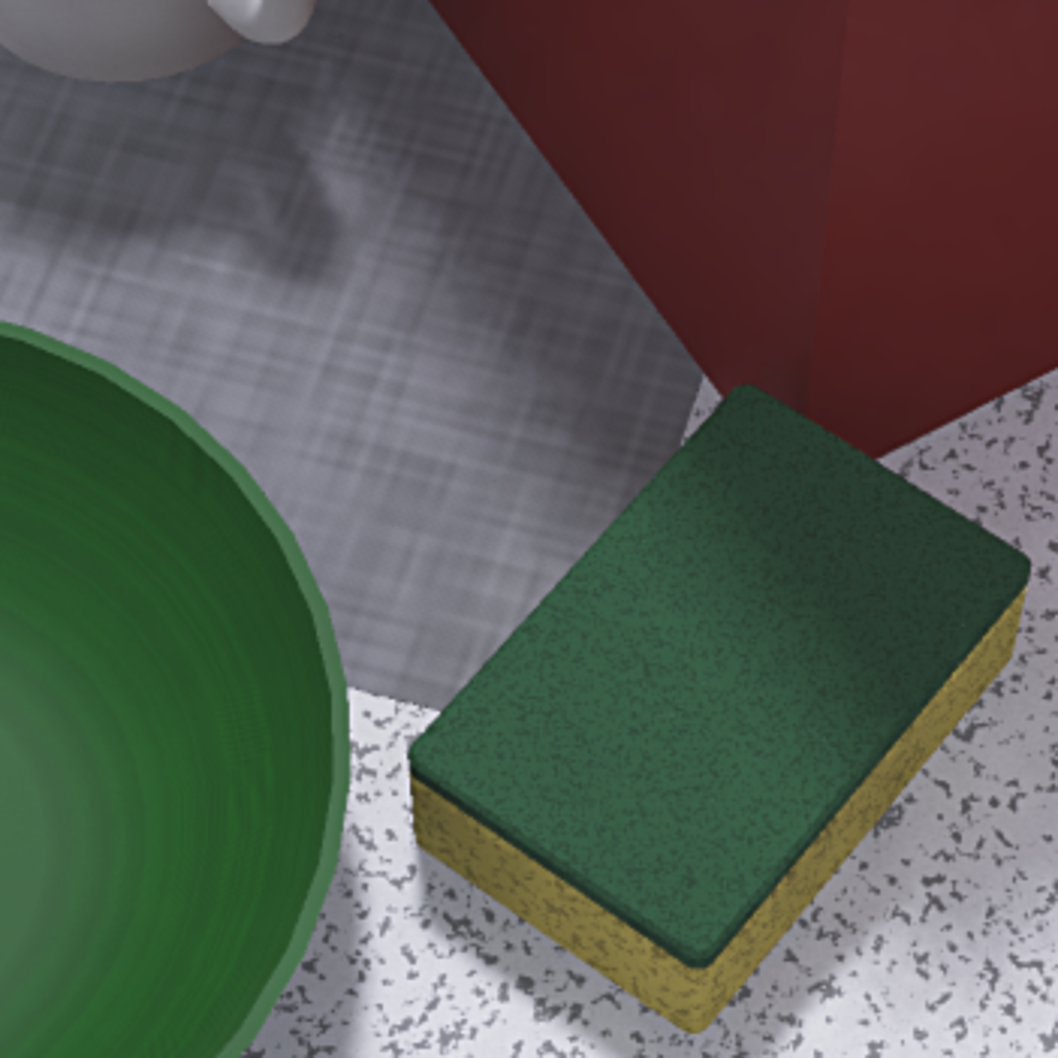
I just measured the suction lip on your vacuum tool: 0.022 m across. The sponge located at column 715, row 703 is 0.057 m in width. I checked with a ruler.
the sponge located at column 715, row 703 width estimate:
0.057 m.
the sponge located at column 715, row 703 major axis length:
0.085 m.
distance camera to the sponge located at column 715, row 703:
0.502 m.
